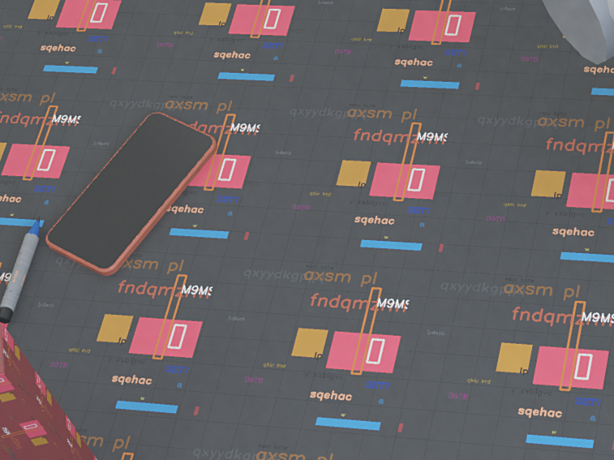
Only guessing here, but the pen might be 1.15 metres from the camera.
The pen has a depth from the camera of 1.48 metres.
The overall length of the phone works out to 0.14 metres.
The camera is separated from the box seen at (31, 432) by 1.27 metres.
